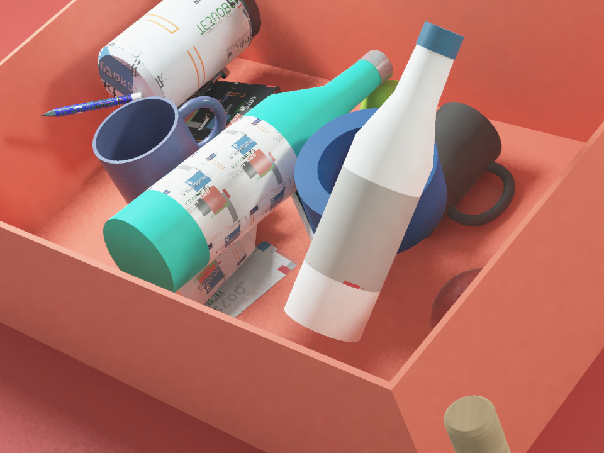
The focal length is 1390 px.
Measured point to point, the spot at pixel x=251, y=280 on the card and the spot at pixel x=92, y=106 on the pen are 23.2 centimeters apart.
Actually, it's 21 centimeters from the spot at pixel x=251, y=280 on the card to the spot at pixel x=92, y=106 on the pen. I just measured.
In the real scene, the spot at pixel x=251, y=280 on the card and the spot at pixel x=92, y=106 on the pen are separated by 21 centimeters, point to point.
